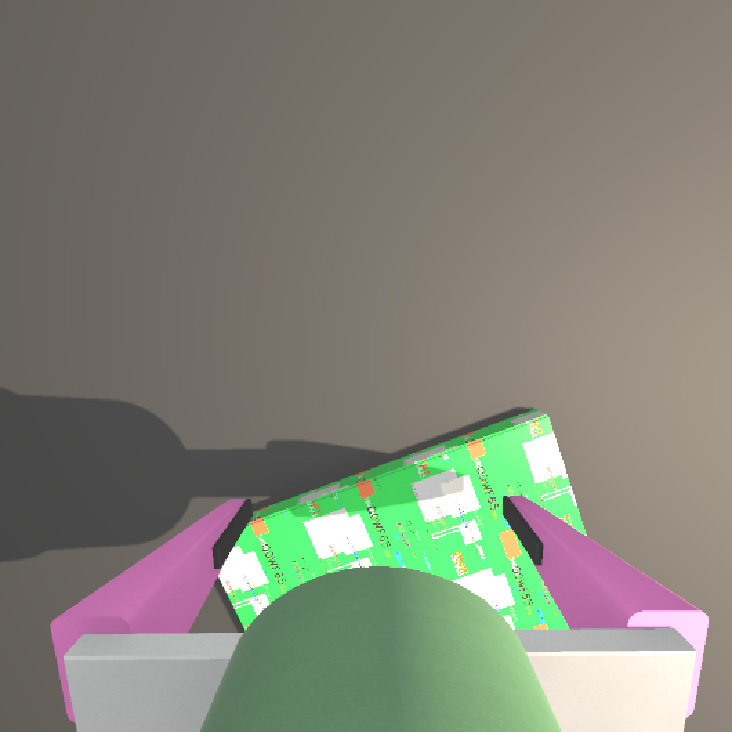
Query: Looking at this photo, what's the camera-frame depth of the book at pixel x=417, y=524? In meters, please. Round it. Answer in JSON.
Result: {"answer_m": 0.17}
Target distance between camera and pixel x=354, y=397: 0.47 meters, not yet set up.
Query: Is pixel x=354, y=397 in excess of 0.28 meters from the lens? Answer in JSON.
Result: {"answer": false}
